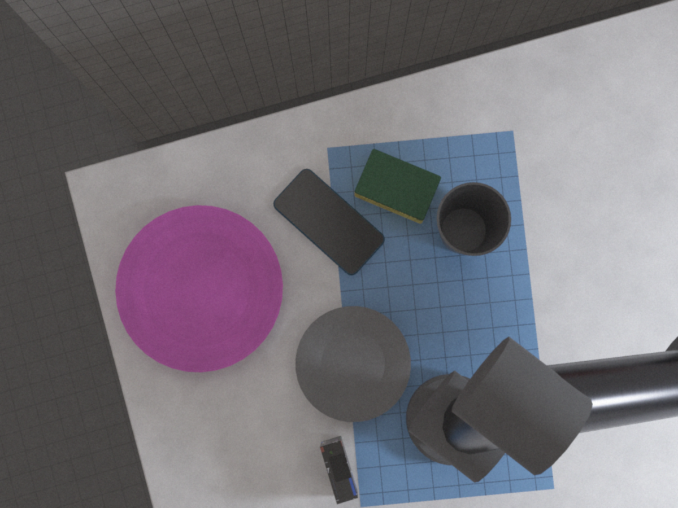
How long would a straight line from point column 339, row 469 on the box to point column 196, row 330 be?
26.4 centimetres
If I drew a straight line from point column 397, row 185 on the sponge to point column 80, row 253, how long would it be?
105.6 centimetres
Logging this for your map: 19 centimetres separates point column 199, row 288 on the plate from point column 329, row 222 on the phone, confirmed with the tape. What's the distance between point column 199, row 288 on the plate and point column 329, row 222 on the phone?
19 centimetres
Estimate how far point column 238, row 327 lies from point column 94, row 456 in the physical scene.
92.9 centimetres
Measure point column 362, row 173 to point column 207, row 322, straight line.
27.9 centimetres
